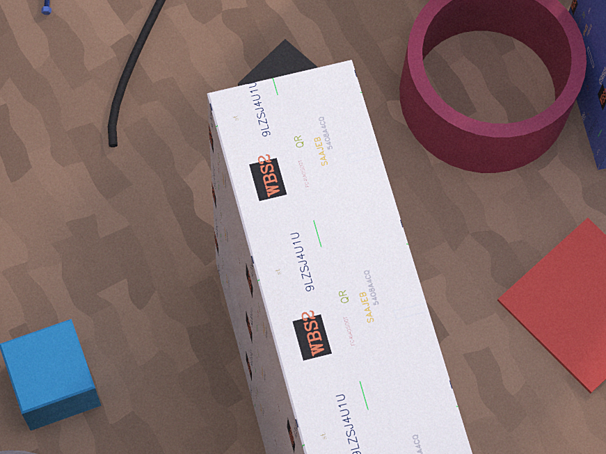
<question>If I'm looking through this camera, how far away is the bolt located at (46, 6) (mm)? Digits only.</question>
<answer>901</answer>
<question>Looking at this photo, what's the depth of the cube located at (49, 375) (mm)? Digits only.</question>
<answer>798</answer>
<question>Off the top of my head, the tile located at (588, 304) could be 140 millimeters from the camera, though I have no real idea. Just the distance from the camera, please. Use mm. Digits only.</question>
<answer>855</answer>
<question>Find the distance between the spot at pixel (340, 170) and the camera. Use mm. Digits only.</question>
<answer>650</answer>
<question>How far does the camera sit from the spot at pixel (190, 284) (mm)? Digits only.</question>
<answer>855</answer>
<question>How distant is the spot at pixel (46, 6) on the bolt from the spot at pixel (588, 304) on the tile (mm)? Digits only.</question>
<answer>330</answer>
